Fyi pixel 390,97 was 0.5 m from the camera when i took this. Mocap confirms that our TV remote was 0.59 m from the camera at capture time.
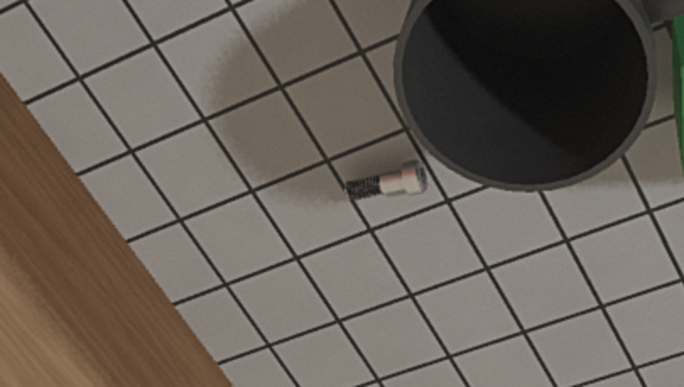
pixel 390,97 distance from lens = 0.5 m
